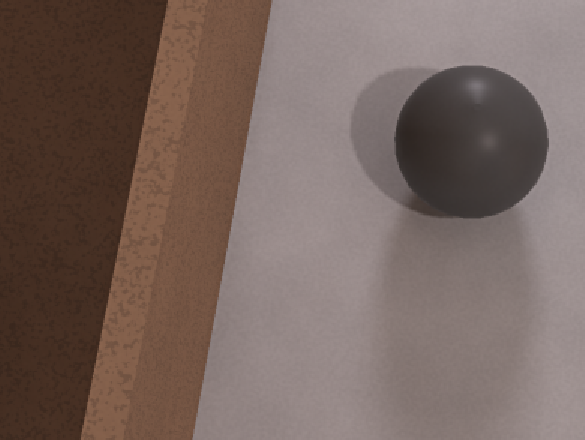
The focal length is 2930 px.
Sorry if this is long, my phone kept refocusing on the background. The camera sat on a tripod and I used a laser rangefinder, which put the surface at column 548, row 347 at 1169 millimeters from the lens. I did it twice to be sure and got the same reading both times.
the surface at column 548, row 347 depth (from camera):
1169 millimeters
